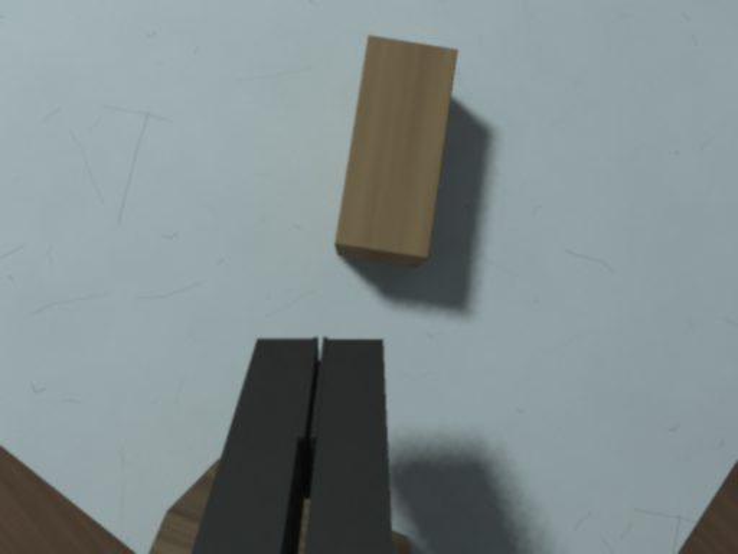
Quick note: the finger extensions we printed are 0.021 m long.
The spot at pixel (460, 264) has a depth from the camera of 0.159 m.
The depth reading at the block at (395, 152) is 0.137 m.
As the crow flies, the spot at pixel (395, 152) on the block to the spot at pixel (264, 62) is 0.064 m.
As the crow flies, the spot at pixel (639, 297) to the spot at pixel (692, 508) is 0.07 m.
